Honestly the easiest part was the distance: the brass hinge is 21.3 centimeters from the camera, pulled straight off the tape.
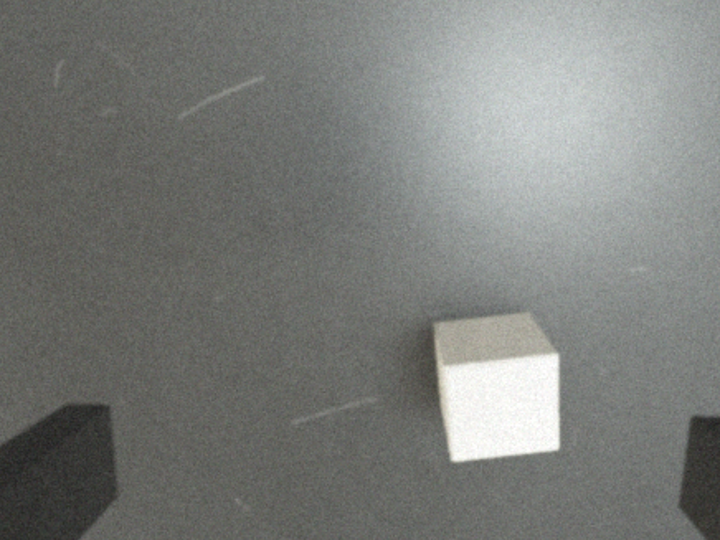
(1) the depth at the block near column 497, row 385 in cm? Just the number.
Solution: 15.4
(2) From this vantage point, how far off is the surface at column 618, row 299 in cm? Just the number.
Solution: 18
